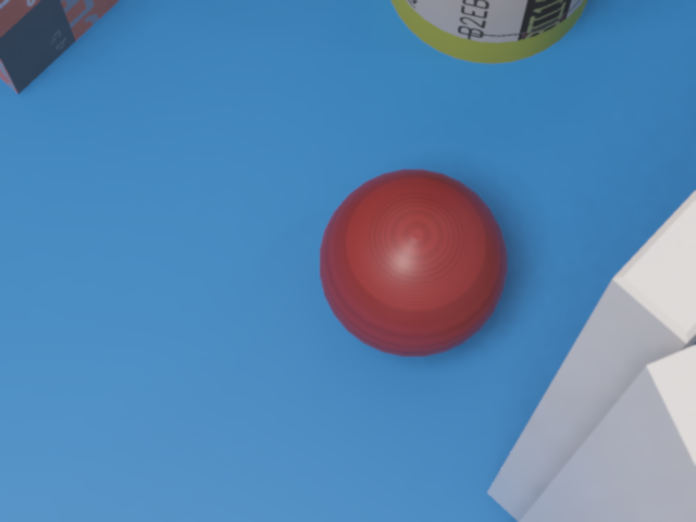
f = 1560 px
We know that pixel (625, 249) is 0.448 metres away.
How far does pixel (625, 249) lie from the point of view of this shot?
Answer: It's 0.448 metres away.
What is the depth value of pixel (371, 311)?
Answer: 0.401 metres.
